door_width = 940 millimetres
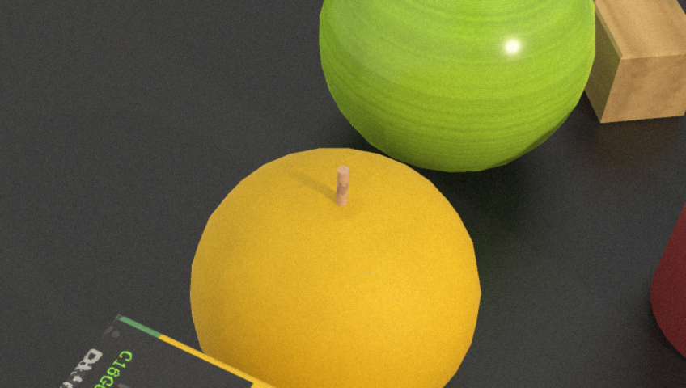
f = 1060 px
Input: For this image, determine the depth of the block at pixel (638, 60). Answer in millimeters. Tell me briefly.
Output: About 321 millimetres from the camera.
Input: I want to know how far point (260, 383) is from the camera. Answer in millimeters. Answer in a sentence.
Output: The camera is 189 millimetres from point (260, 383).
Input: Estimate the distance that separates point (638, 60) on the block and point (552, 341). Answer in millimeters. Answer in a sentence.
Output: My estimate is 95 millimetres.
